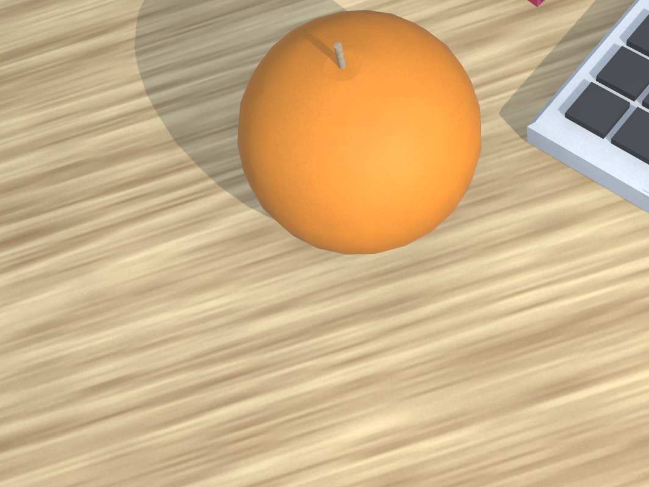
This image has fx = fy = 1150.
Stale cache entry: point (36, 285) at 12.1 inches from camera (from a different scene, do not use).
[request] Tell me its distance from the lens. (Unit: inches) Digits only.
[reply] 16.7
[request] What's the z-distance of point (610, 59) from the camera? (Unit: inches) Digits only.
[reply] 16.1
